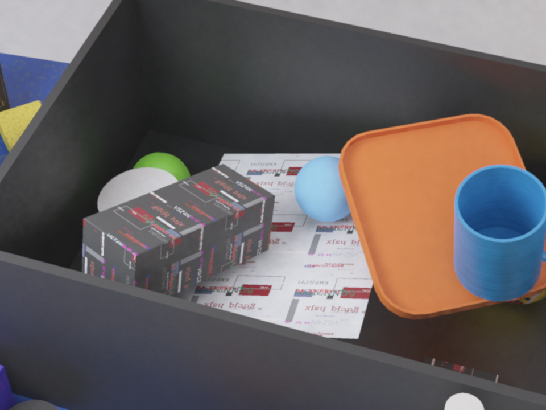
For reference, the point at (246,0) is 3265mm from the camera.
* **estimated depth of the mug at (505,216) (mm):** 1354
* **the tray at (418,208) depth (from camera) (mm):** 1392
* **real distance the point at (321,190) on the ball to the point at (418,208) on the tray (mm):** 114
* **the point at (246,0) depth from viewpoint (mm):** 3265
